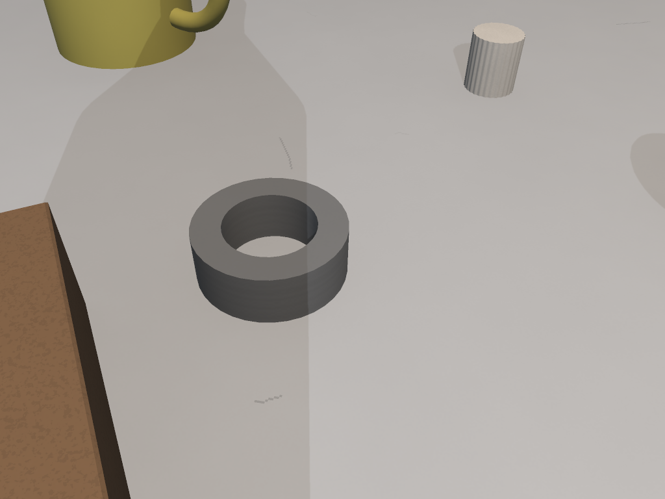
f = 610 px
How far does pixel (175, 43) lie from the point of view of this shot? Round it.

around 33 cm

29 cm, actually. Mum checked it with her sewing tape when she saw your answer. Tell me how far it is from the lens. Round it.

29 cm

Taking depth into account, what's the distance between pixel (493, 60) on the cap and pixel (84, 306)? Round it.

around 19 cm

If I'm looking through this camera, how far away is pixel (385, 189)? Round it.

around 22 cm

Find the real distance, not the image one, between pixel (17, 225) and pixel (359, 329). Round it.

around 9 cm

